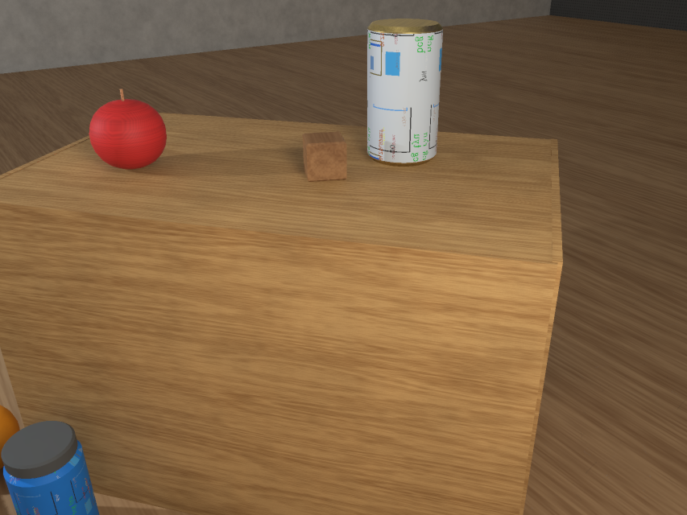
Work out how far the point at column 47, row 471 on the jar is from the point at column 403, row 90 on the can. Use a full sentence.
In the real scene, the point at column 47, row 471 on the jar and the point at column 403, row 90 on the can are separated by 44.3 cm, point to point.
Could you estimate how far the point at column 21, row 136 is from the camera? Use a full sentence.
In camera coordinates, the point at column 21, row 136 has a depth of 181.2 cm.
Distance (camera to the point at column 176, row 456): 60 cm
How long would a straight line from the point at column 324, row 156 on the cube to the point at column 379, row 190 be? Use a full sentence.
As the crow flies, the point at column 324, row 156 on the cube to the point at column 379, row 190 is 5.6 cm.
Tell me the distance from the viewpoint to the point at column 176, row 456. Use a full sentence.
The point at column 176, row 456 is at a depth of 60 cm.
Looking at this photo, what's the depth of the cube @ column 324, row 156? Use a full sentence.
The cube @ column 324, row 156 has a depth from the camera of 54.9 cm.
